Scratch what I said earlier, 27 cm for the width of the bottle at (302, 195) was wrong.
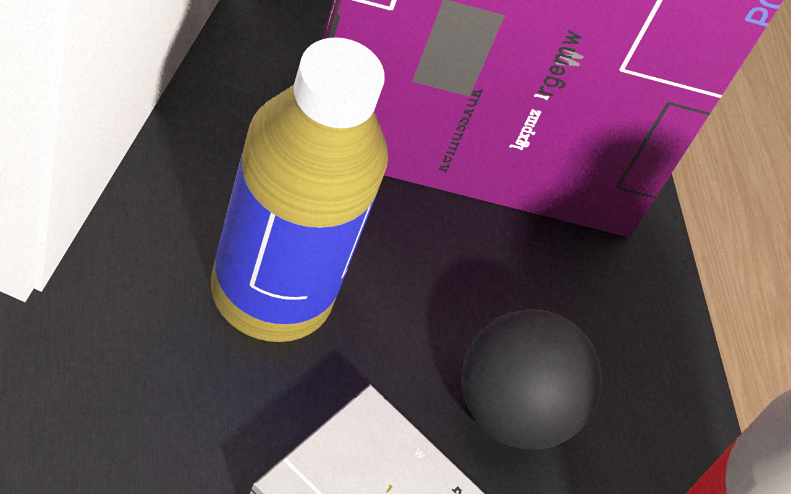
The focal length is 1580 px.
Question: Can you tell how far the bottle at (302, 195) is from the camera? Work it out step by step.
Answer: True size ≈ 5.2 cm
Endpoints: (239, 164), (368, 213)
Apparent size = √((368 − 239)² + (213 − 164)²) = 138 px
Distance from the camera = focal length × true size ÷ apparent size = 1580 × 5.2 ÷ 138 = 59.5 cm
